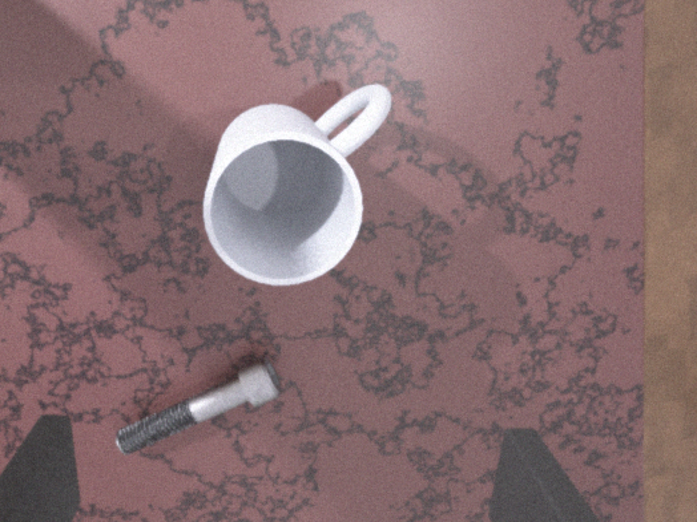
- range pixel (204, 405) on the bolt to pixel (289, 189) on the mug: 0.16 m
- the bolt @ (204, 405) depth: 0.37 m
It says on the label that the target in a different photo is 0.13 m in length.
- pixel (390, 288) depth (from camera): 0.39 m
